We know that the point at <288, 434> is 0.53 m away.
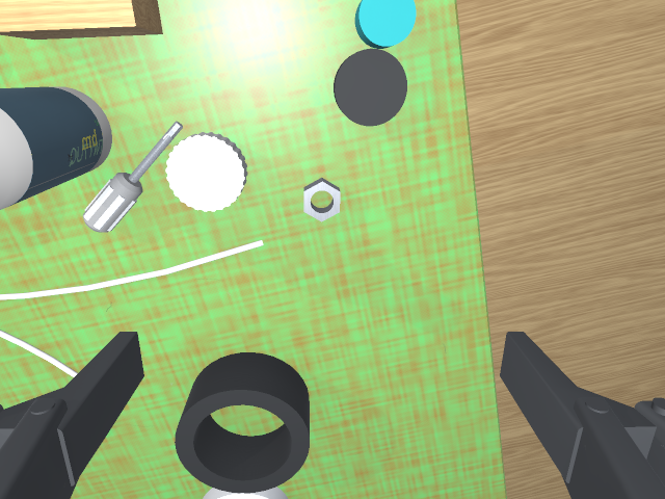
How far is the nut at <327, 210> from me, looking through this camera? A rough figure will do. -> 0.45 m
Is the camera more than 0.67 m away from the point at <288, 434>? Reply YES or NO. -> NO
